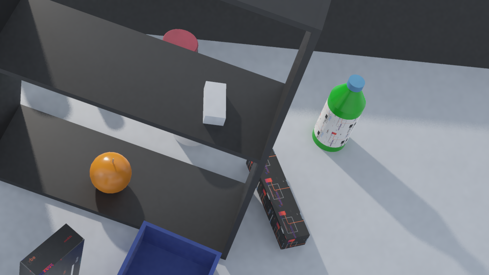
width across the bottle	0.07 metres.
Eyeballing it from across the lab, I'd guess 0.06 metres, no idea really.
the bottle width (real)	0.07 metres.
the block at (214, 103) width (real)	0.03 metres.
